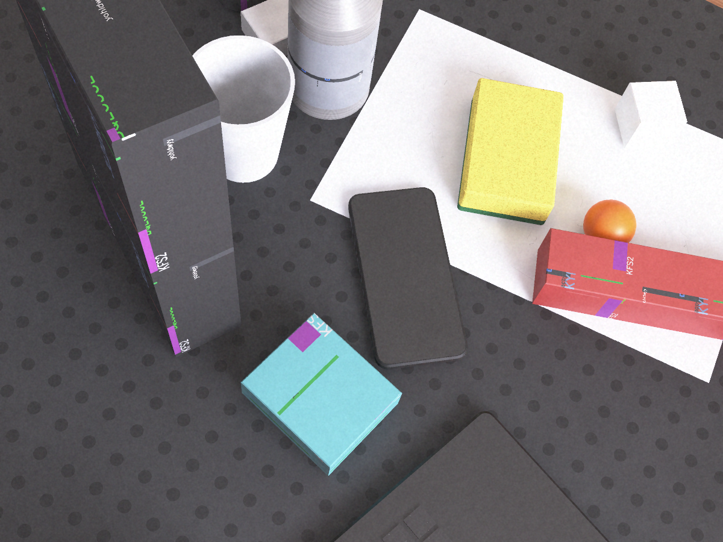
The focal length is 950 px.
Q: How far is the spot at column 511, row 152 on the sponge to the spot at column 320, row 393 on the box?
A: ~245mm
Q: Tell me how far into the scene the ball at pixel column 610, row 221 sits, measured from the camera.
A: ~715mm
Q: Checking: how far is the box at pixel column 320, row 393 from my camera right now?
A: ~654mm
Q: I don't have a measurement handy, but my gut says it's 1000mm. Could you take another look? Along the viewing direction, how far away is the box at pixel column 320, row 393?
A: ~654mm
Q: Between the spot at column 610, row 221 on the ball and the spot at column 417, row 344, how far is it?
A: ~174mm
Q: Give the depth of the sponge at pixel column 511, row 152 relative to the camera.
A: ~741mm
